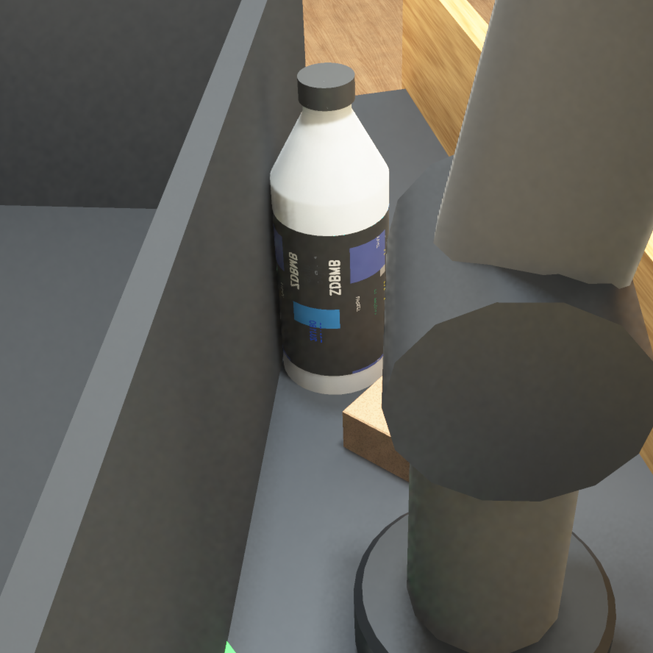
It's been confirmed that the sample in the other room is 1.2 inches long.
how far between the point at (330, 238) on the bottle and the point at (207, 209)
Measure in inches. 6 inches
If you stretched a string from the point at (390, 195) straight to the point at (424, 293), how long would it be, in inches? 18.9 inches
